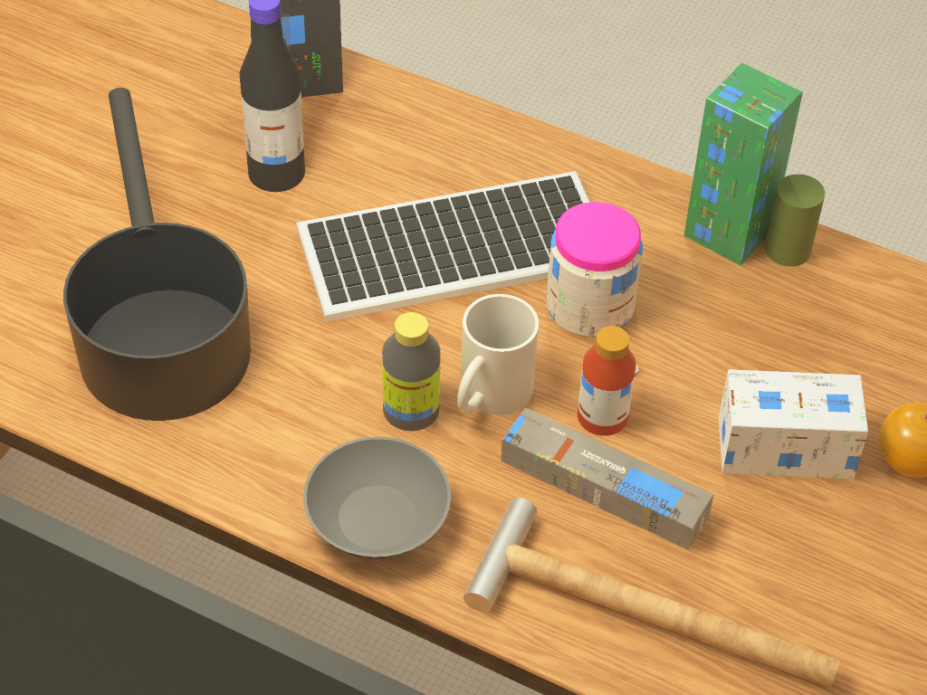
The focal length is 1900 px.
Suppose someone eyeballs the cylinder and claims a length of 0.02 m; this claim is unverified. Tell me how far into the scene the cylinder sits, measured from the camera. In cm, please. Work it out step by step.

Real span ≈ 9.7 cm
Opposite edges: (785, 265), (804, 174)
Span in the image = √((804 - 785)² + (265 - 174)²) = 93 px
Distance = focal length × real span / span in the image = 1900 × 9.7 / 93 = 198.2 cm
